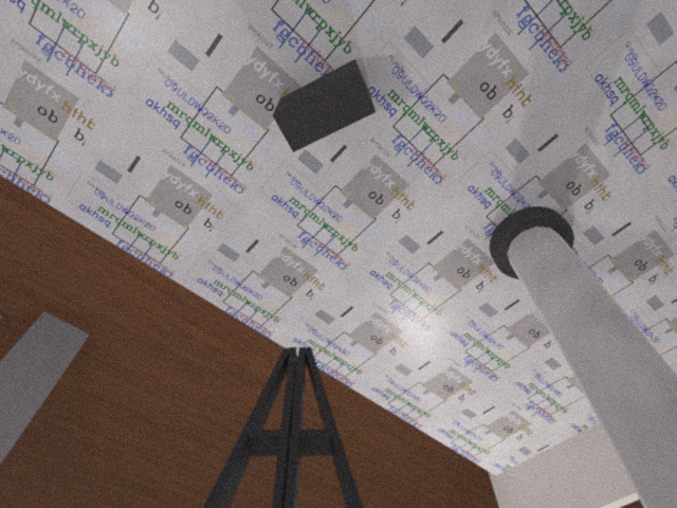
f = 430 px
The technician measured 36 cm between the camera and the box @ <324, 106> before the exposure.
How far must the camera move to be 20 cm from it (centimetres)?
16 cm

